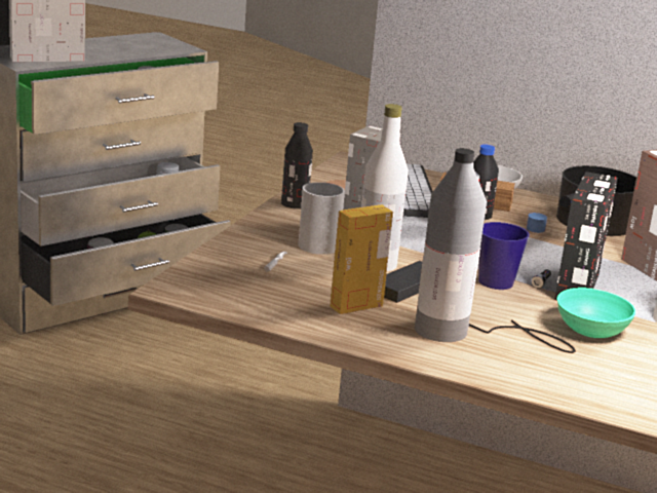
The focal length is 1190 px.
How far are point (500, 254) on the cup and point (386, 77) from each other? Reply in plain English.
Roughly 0.93 meters in a straight line.
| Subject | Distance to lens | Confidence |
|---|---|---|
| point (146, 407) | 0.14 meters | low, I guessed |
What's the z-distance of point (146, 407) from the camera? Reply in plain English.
3.2 meters or so.
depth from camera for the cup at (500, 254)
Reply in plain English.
Depth: 2.1 meters.
